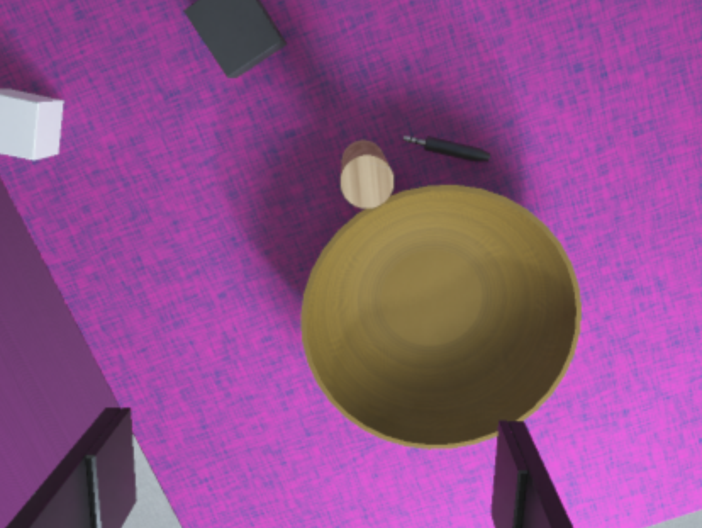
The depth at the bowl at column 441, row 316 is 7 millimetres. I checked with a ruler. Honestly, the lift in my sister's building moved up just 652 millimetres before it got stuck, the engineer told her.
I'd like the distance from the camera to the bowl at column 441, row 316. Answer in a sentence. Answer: About 399 millimetres, going by the photo. Is 7 millimetres a typo?
